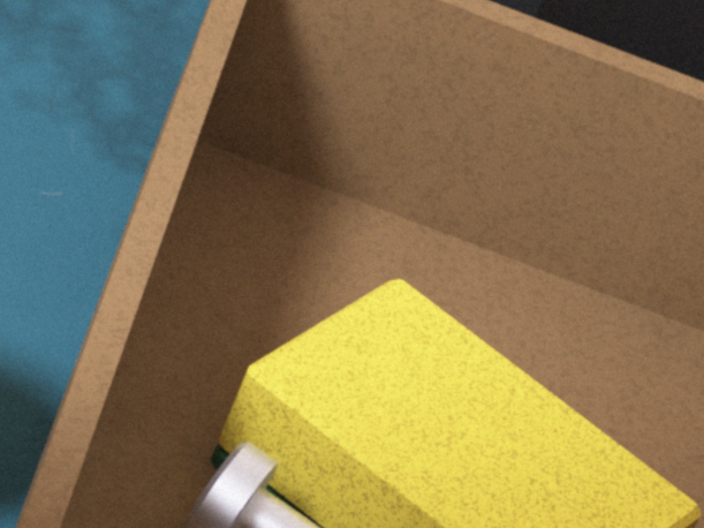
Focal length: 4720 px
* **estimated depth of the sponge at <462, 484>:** 1189 mm
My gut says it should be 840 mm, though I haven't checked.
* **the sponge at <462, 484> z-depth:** 1189 mm
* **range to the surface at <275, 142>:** 1319 mm
